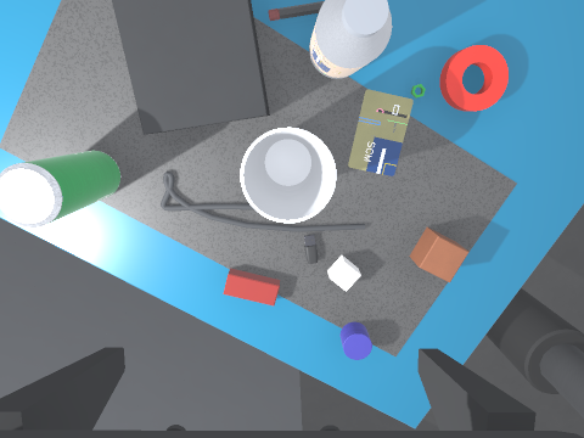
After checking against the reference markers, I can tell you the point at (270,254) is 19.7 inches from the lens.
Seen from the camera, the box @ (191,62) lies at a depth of 15.4 inches.
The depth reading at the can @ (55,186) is 13.6 inches.
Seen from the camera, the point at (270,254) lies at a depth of 19.7 inches.
